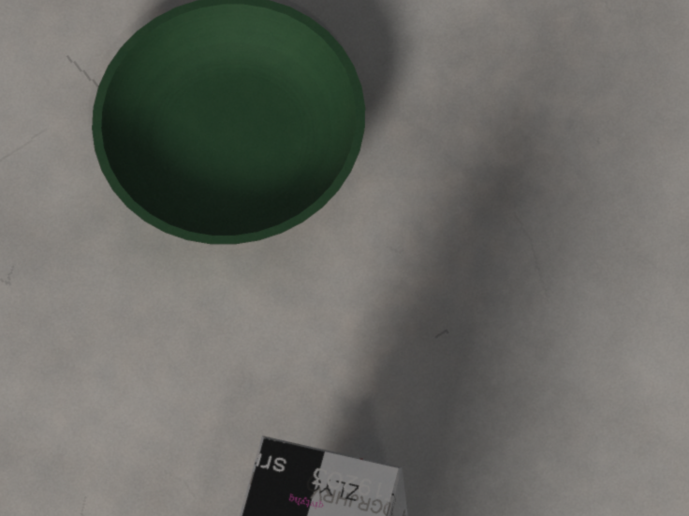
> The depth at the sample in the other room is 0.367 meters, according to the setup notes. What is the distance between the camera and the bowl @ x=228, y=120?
1.081 meters
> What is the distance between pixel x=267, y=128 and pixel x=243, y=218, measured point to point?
0.033 meters
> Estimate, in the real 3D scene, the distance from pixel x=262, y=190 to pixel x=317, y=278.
0.034 meters
